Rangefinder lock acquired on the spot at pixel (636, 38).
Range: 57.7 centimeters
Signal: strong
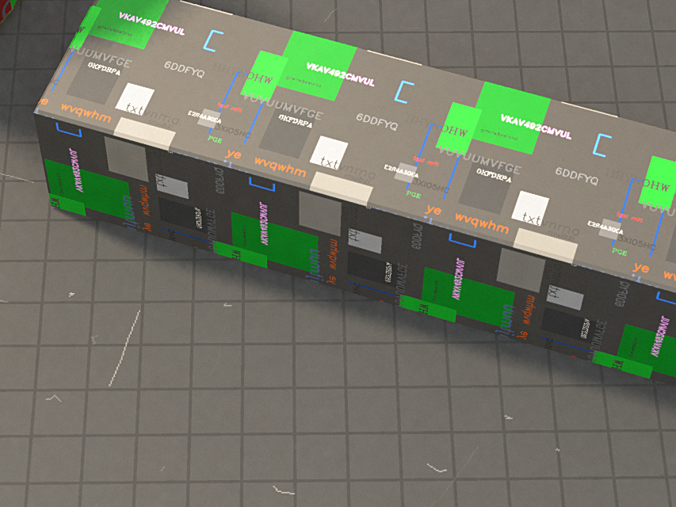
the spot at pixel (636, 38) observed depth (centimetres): 57.7
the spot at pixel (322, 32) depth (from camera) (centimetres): 57.6
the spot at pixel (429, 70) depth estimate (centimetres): 51
